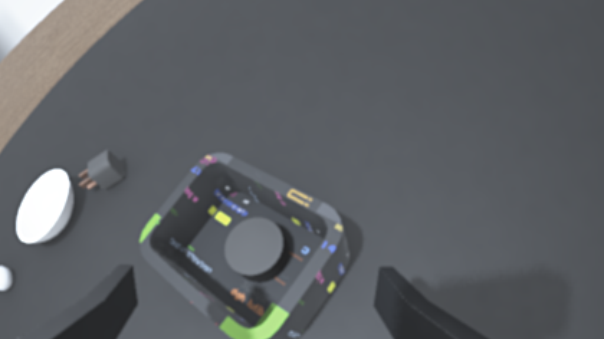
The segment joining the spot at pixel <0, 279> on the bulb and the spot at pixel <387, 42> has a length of 463mm.
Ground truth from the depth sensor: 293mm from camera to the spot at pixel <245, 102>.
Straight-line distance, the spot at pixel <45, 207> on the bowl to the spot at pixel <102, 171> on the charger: 100mm.
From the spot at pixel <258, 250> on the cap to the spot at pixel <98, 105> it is 303mm.
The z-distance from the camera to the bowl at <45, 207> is 280mm.
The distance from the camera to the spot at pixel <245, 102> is 293mm.
